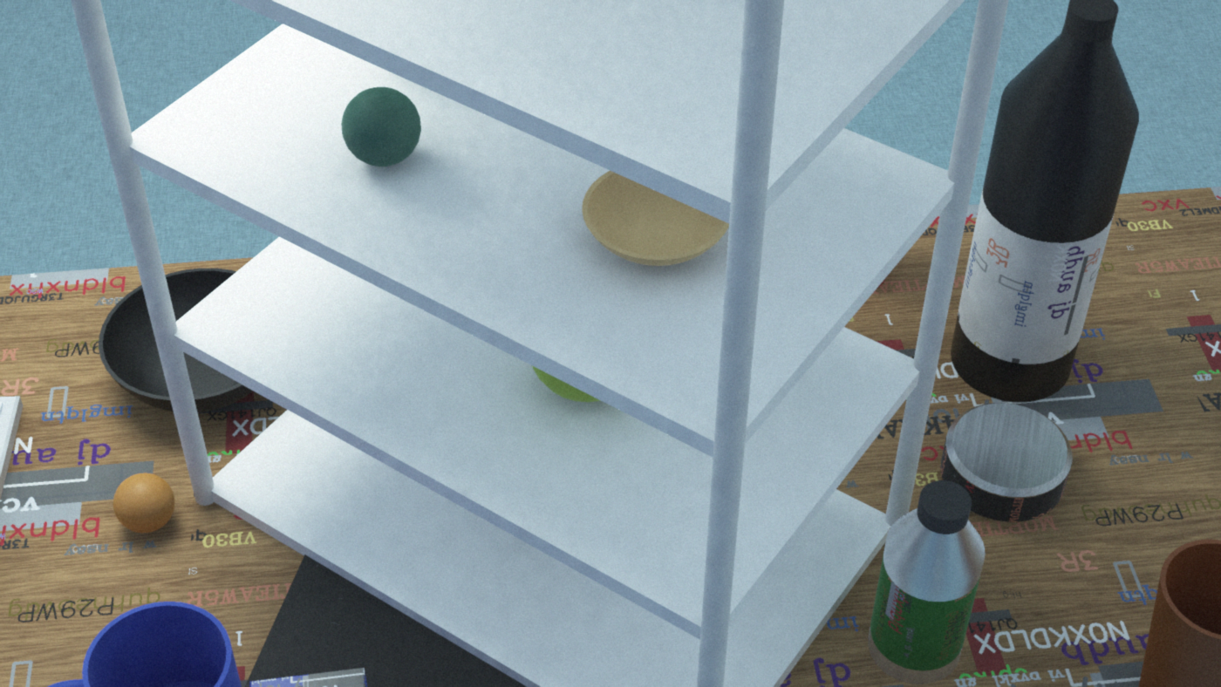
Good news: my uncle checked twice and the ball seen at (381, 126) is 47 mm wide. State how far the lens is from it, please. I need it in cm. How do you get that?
Physical size = 4.7 cm (from the question)
Edge pixels: (353, 98), (409, 154)
Size in pixels = sqrt((409 - 353)**2 + (154 - 98)**2) = 79 px
Focal length ~ 1800 px
Depth = focal length * physical size / size in pixels = 1800 * 4.7 / 79 = 107.1 cm
